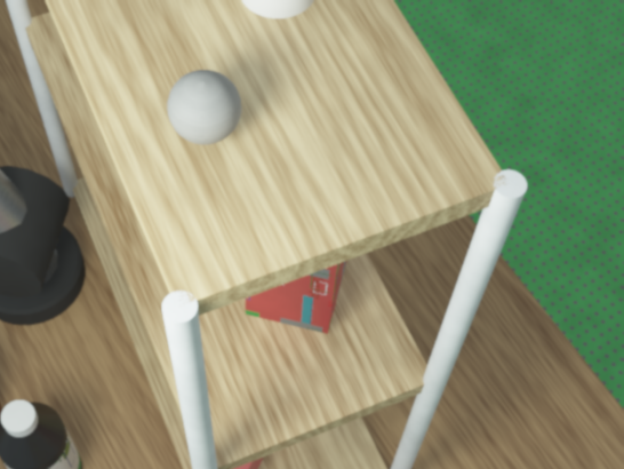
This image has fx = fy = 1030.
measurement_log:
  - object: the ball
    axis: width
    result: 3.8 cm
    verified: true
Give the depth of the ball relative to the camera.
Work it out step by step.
Physical size ≈ 3.8 cm (as stated)
Endpoints: (168, 107), (240, 107)
Size in pixels = 240 − 168 = 72 px
Distance = focal length × physical size / size in pixels = 1030 × 3.8 / 72 = 54.4 cm
